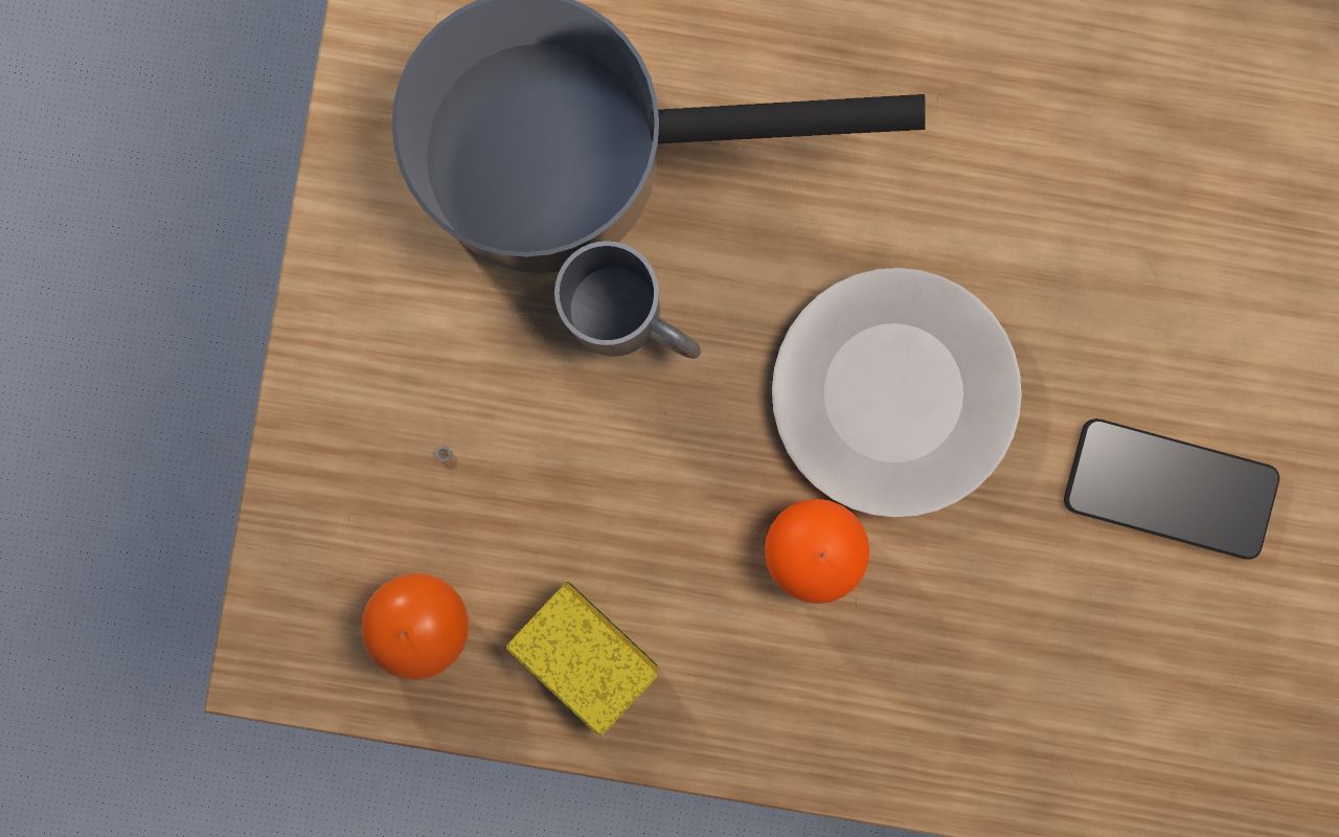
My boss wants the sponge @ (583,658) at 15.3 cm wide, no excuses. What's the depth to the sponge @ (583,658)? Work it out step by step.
Real span: about 6.0 cm
Edges: (552, 691), (614, 626)
Span in the image = sqrt((614 - 552)^2 + (691 - 626)^2) = 90 px
Focal length: about 1320 px
Depth = focal length * real span / span in the image = 1320 * 6.0 / 90 = 88.0 cm
